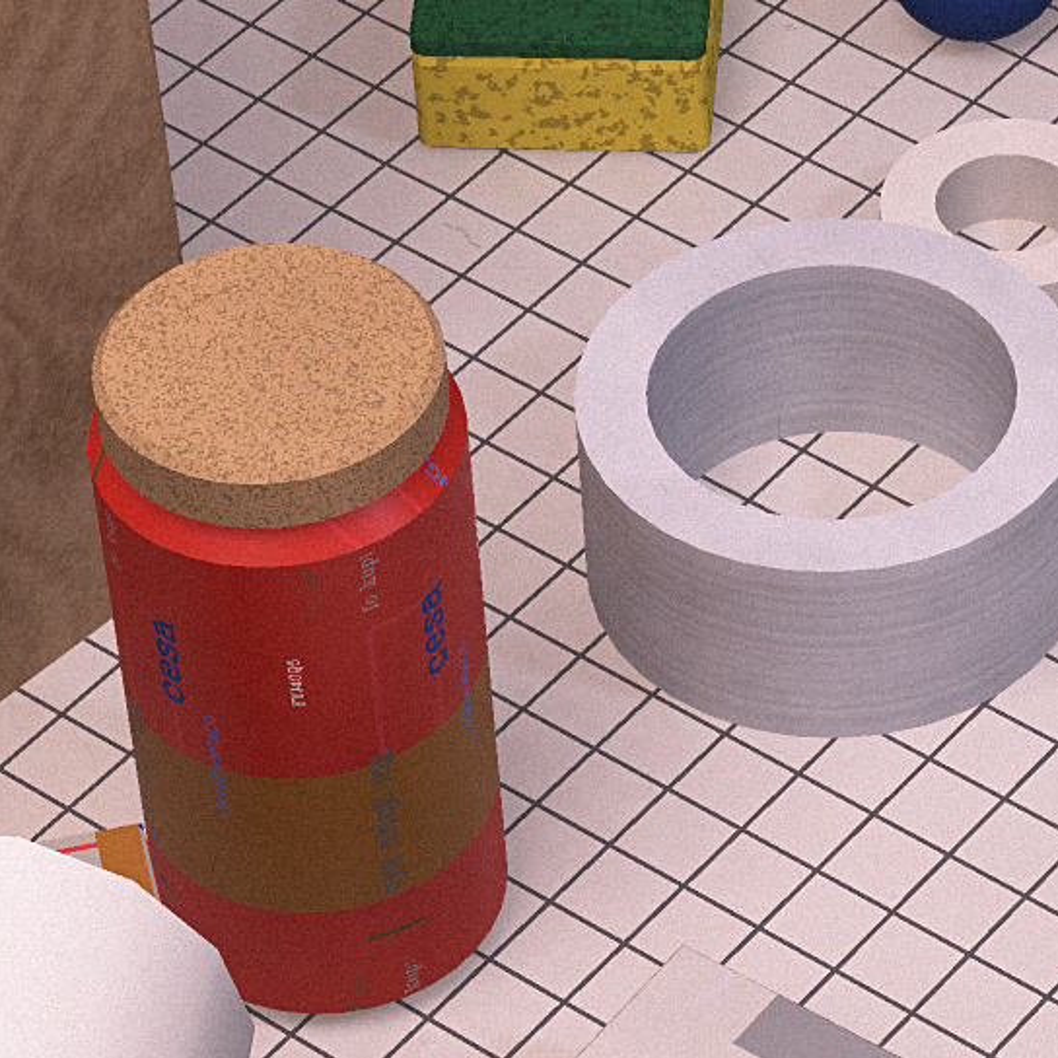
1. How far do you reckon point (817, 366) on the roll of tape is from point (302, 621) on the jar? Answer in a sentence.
The direct distance between point (817, 366) on the roll of tape and point (302, 621) on the jar works out to 21.3 cm.
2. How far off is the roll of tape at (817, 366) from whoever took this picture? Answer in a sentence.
The range from the camera to the roll of tape at (817, 366) is 126 cm.
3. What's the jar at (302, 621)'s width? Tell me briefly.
Width-wise, the jar at (302, 621) comes in at 6.8 cm.
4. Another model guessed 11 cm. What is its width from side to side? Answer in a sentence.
The span of the jar at (302, 621) from edge to edge is 6.8 cm.
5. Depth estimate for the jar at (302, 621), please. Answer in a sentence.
The range from the camera to the jar at (302, 621) is 107.5 cm.
